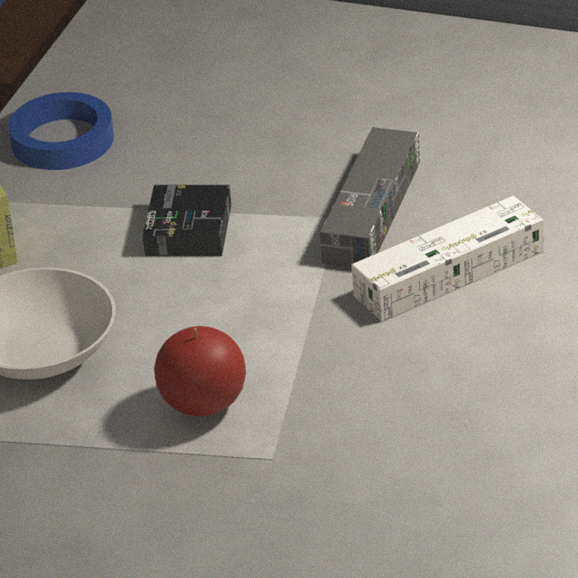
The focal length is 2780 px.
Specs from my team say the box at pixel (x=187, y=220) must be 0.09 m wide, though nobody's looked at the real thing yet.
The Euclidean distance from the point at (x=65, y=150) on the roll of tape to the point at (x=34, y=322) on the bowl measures 0.25 m.
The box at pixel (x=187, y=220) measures 0.08 m across.
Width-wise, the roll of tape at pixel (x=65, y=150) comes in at 0.1 m.
